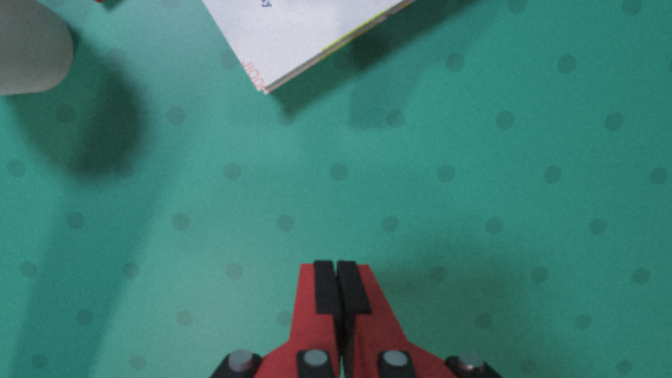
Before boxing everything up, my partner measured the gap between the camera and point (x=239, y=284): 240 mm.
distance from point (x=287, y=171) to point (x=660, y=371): 300 mm
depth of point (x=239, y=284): 240 mm
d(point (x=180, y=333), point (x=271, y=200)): 114 mm
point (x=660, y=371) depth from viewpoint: 284 mm
